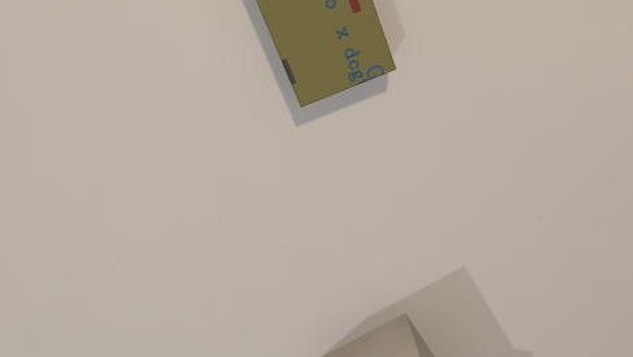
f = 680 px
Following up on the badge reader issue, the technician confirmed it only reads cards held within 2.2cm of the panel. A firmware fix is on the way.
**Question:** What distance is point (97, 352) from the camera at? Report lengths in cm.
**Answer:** approx. 47cm

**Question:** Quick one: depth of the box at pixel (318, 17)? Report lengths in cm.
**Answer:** approx. 37cm

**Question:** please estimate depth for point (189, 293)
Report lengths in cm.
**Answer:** approx. 46cm

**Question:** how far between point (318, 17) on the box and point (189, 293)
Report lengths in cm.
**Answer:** approx. 21cm

